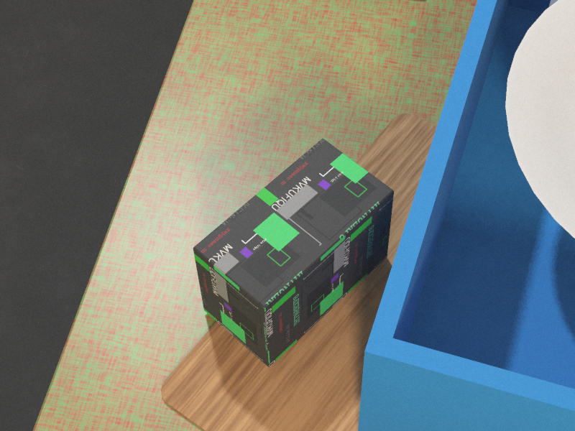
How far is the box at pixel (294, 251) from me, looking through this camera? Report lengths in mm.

651 millimeters

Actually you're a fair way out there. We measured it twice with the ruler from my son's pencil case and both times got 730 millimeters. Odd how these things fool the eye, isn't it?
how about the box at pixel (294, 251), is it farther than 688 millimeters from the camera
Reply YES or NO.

YES

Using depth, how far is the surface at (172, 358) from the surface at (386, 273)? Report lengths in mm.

173 millimeters

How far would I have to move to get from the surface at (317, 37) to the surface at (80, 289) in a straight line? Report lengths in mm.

854 millimeters

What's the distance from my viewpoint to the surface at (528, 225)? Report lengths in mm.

840 millimeters

